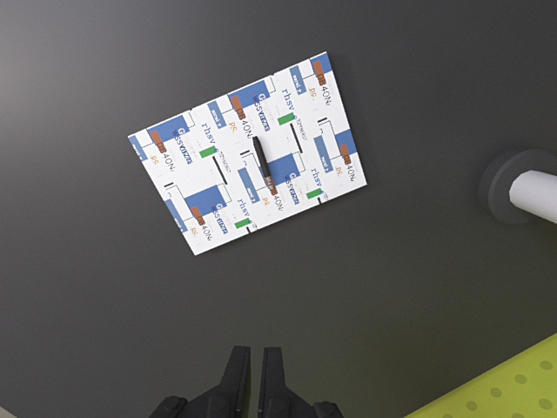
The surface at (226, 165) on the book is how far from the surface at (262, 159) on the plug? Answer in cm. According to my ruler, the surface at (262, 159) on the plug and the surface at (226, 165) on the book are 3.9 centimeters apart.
3.9 centimeters
